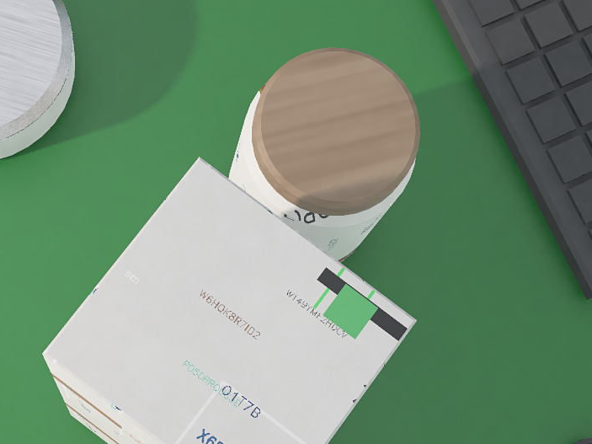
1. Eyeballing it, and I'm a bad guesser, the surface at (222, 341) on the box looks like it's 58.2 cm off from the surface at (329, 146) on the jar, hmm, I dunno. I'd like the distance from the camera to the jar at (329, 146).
approx. 47.5 cm
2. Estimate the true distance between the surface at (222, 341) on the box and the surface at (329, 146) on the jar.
approx. 12.2 cm
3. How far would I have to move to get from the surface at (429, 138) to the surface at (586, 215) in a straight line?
approx. 7.4 cm
